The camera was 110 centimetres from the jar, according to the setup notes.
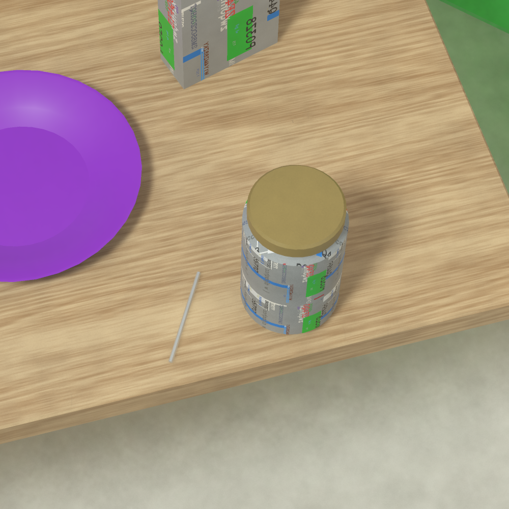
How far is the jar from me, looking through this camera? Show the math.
Depth = 110.0 cm (your figure)
So the depth is 110.0 cm.
